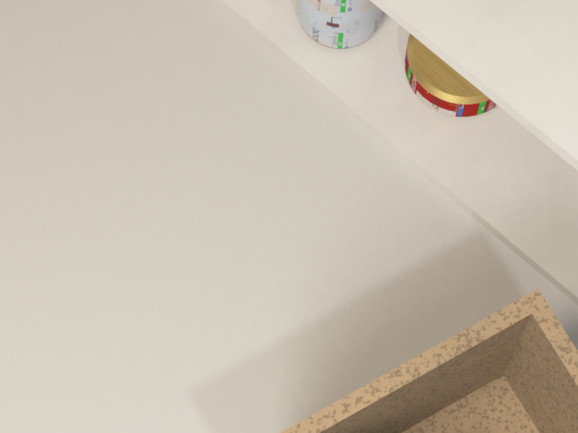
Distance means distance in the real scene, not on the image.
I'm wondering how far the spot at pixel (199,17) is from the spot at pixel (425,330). 30 centimetres
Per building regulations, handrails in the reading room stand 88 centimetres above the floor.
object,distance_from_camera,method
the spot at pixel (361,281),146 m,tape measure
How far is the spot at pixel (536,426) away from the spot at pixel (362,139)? 25 centimetres
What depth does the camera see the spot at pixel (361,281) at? 146 m can't be right. It looks like about 146 centimetres.
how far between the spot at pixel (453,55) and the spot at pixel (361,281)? 25 centimetres
